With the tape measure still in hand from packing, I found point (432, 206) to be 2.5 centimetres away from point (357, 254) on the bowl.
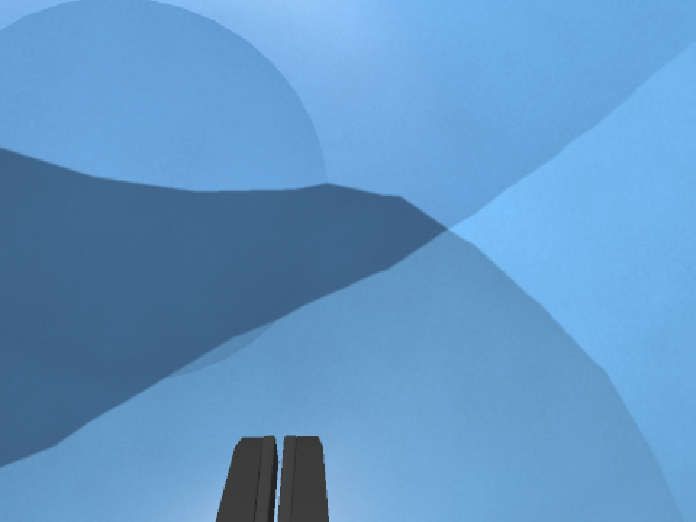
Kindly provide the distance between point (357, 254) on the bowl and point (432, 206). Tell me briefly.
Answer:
It comes to 2.5 centimetres.
